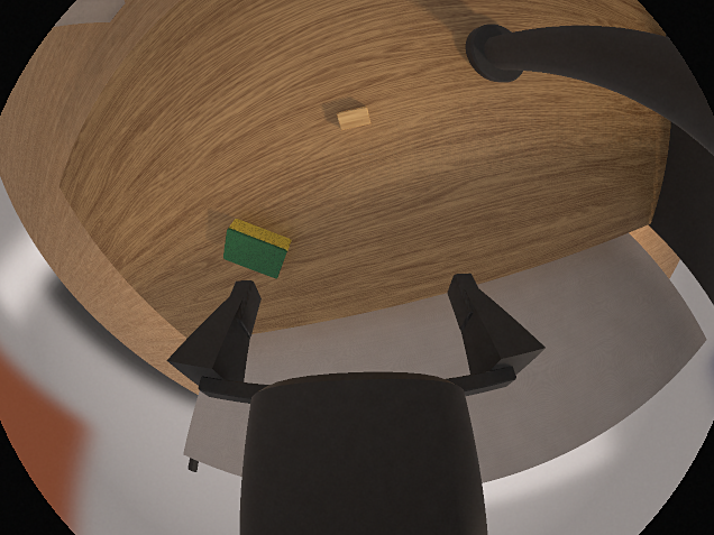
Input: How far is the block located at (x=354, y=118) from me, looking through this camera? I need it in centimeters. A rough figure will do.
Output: Approximately 27 centimetres
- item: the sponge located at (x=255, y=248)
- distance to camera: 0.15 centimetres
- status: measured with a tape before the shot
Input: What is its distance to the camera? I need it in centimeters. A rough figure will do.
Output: About 39 centimetres, going by the photo. Is 0.15 centimetres a typo?
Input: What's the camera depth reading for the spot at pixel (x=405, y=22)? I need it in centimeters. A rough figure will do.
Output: Approximately 19 centimetres
